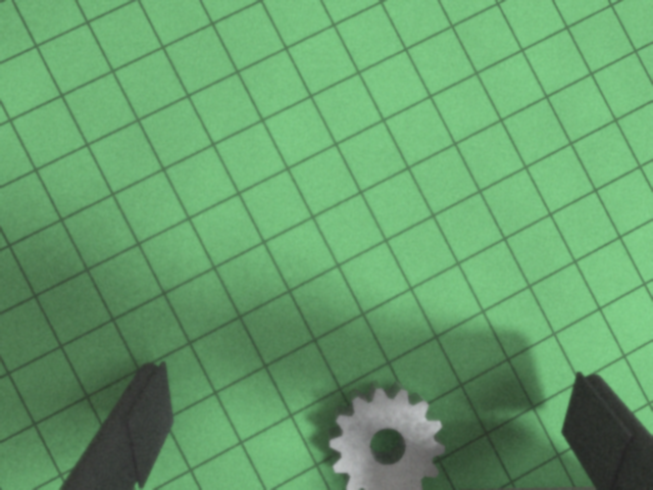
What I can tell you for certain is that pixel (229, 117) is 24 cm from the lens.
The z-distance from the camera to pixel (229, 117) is 24 cm.
